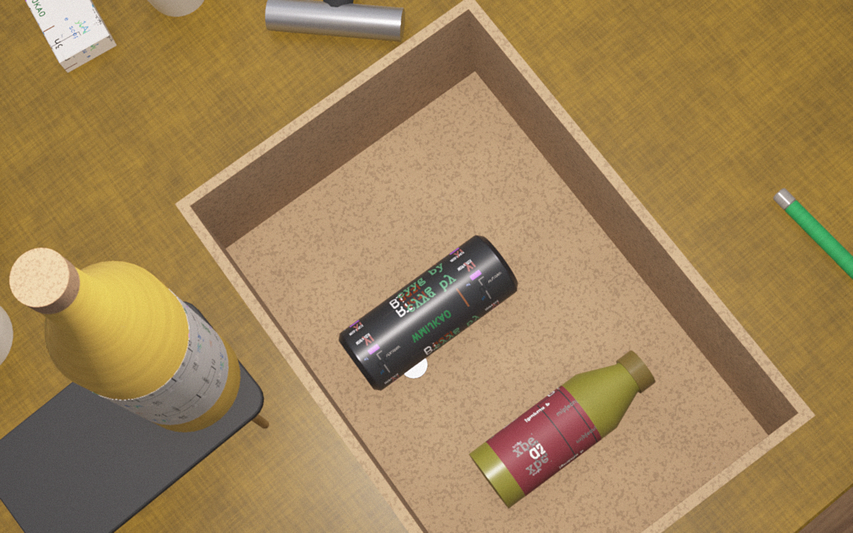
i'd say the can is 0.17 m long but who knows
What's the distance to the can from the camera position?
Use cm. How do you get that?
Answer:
Real size: about 13.4 cm
Edge pixels: (355, 365), (503, 257)
Apparent size = sqrt((503 - 355)^2 + (365 - 257)^2) = 183 px
Focal length: about 1360 px
Distance from the camera = focal length * real size / apparent size = 1360 * 13.4 / 183 = 99.6 cm
